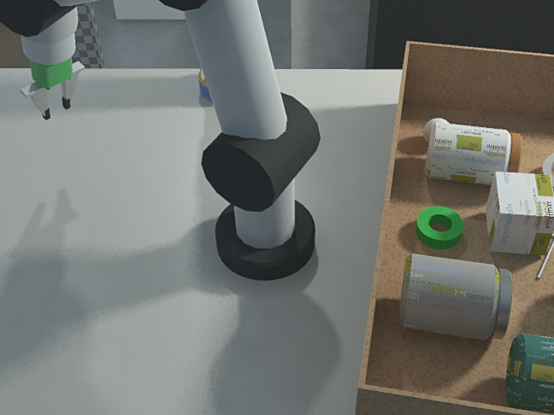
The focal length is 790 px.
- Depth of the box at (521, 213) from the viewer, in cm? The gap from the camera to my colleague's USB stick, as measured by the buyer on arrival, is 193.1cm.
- 98.8cm
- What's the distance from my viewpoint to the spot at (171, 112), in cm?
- 126.4cm
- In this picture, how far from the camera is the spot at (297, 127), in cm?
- 92cm
